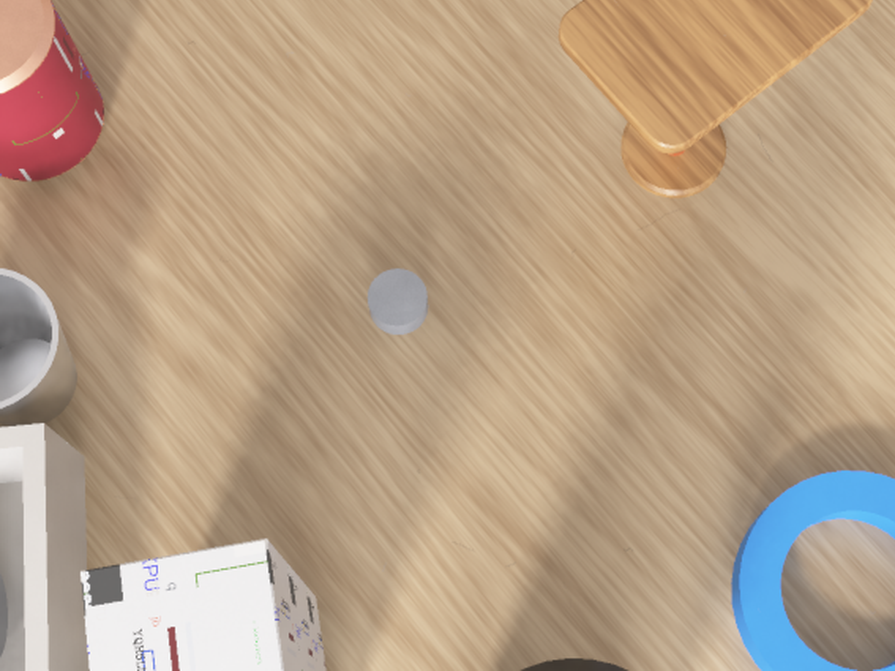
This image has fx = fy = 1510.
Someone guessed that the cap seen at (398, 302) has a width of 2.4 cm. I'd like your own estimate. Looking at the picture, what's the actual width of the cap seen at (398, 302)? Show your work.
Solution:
Depth ≈ 77.1 cm
Endpoints: (368, 301), (426, 301)
Apparent size = 426 - 368 = 58 px
Actual size = depth · apparent size / focal length = 77.1 · 58 / 1510 = 3.0 cm
